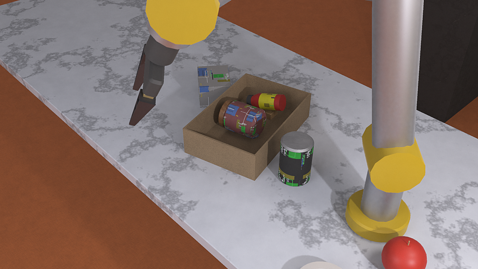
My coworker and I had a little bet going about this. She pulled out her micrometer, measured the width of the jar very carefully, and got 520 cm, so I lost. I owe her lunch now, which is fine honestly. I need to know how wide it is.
Roughly 7.5 cm. The 520 cm figure must have the wrong number or unit.

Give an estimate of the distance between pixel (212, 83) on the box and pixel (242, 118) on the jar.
18.6 cm

